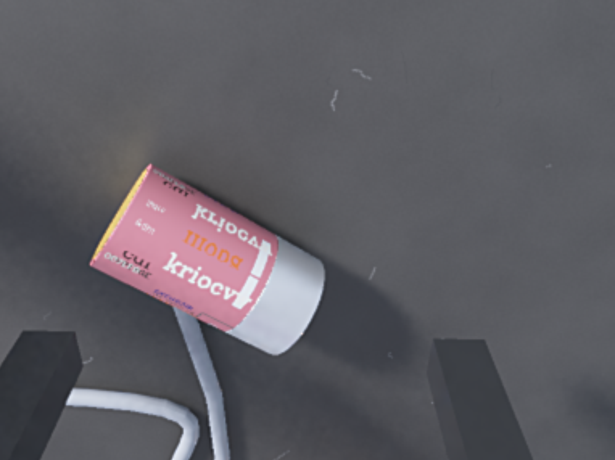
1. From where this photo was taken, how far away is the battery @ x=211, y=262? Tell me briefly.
148 millimetres, roughly.
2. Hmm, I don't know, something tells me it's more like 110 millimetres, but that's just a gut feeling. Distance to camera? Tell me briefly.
The depth is 148 millimetres.
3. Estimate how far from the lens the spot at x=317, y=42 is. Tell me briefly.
146 millimetres.
